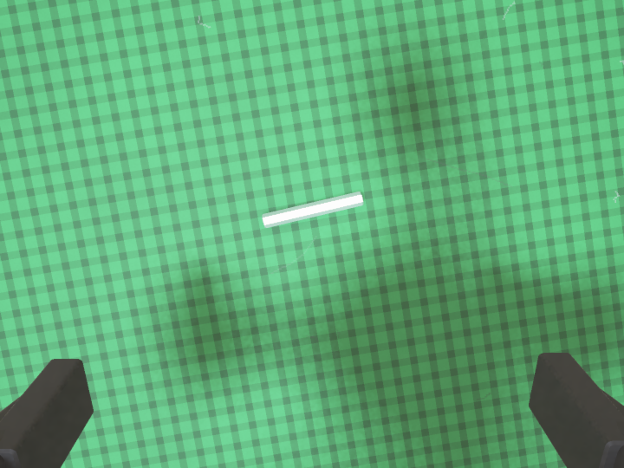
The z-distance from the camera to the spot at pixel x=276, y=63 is 18.9 centimetres.
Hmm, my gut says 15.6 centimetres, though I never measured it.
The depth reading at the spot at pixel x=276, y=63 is 18.9 centimetres.
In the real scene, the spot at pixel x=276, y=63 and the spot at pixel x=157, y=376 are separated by 14 centimetres, point to point.
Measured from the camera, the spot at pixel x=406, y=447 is 20.1 centimetres away.
